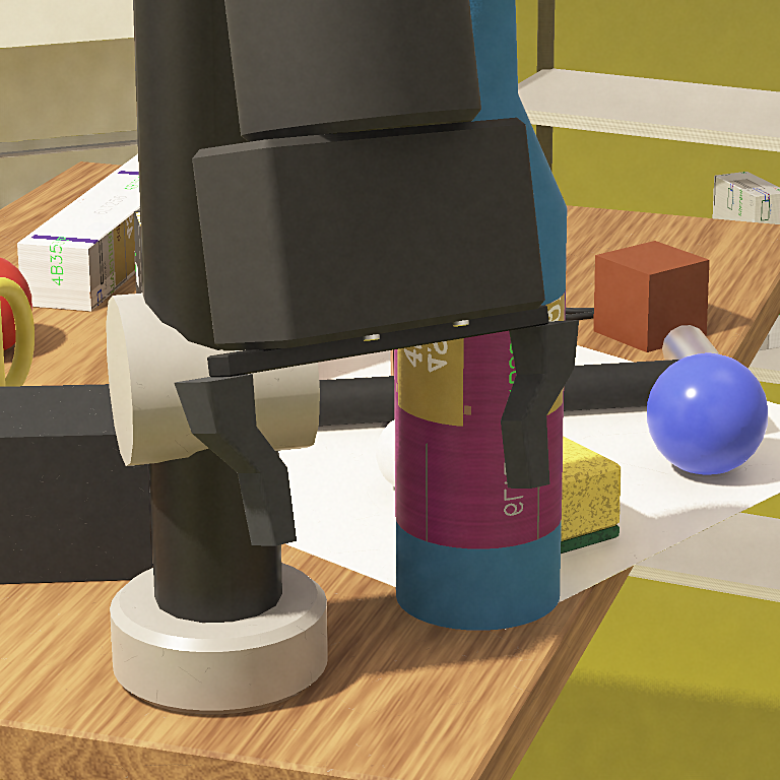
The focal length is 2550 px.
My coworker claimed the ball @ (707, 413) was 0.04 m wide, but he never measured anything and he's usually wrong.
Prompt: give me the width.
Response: About 0.06 m

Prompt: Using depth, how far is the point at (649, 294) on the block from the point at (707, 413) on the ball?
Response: About 0.21 m

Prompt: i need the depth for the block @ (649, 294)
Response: About 1.48 m

